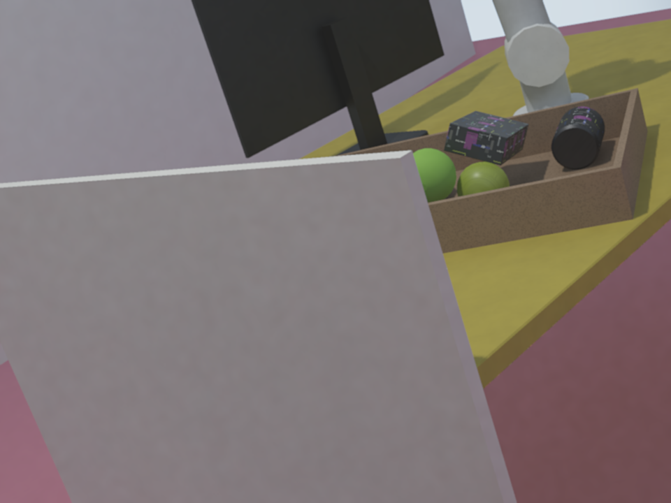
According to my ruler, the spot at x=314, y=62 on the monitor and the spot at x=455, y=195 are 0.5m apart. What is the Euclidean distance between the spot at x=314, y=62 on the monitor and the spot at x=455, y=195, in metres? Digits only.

0.5

